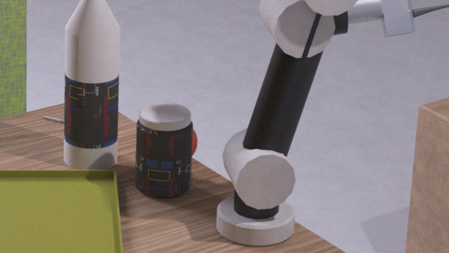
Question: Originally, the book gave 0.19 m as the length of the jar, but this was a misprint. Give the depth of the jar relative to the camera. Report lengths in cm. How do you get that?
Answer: Actual size ≈ 15.2 cm
Edge pixels: (162, 198), (165, 102)
Size in pixels = sqrt((165 - 162)^2 + (198 - 102)^2) = 96 px
Focal length ≈ 1790 px
Distance from the camera = focal length * actual size / size in pixels = 1790 * 15.2 / 96 = 283.4 cm
